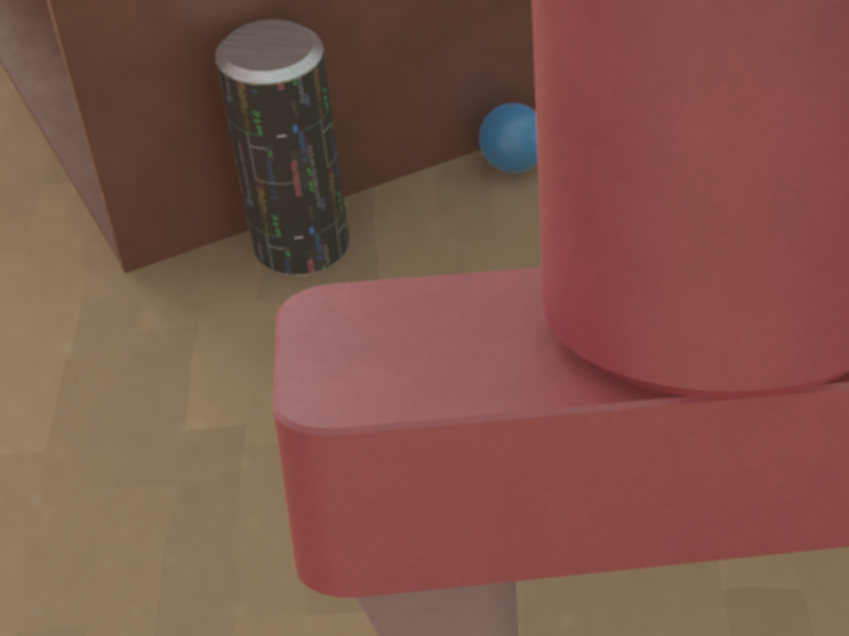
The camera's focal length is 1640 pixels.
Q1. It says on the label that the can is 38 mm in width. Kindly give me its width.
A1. 38 mm

